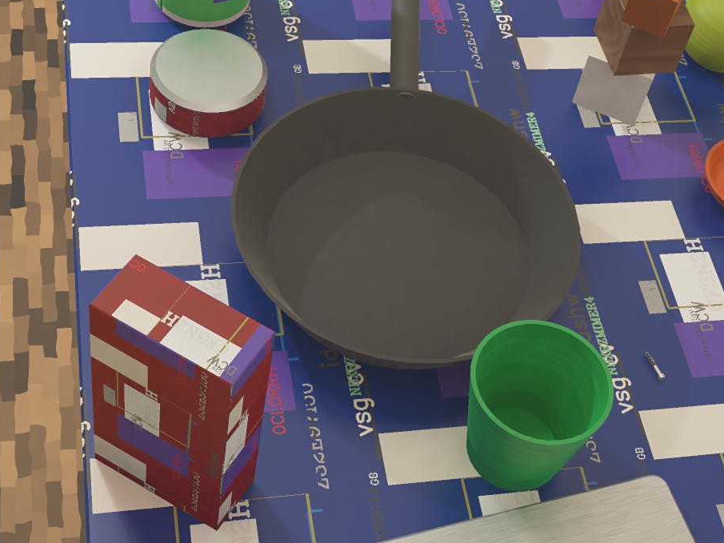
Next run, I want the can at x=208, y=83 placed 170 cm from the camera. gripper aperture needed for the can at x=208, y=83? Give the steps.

Depth ≈ 98.7 cm
Endpoints: (150, 83), (266, 83)
Span in pixels = 266 - 150 = 116 px
Focal length ≈ 1370 px
Real span = depth × span in pixels / focal length = 98.7 × 116 / 1370 = 8.4 cm
